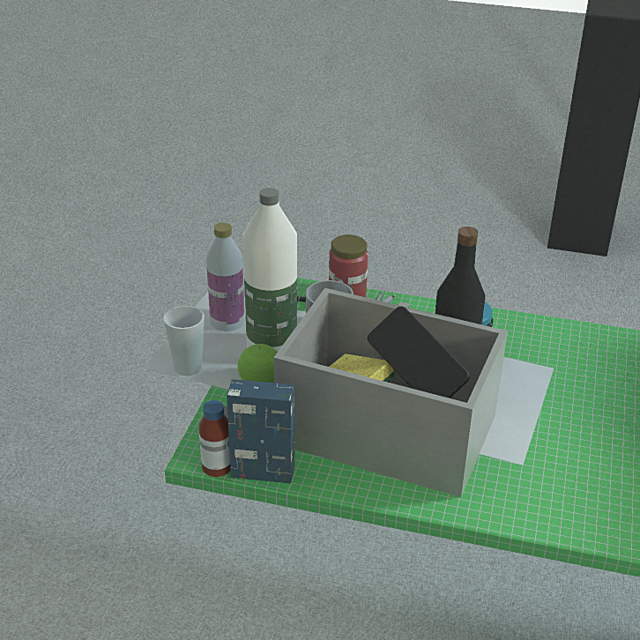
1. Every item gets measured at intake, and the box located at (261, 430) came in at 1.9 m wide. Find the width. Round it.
1.9 m can't be right. It looks like about 0.1 m.
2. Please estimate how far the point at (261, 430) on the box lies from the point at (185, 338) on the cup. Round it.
0.3 m.
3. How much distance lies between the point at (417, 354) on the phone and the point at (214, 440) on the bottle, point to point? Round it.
0.3 m.
